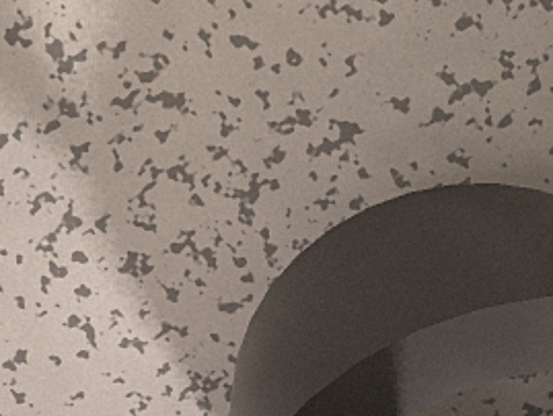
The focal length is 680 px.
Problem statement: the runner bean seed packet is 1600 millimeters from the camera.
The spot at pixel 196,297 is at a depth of 139 millimeters.
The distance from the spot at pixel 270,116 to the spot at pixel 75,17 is 39 millimeters.
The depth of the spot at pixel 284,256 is 136 millimeters.
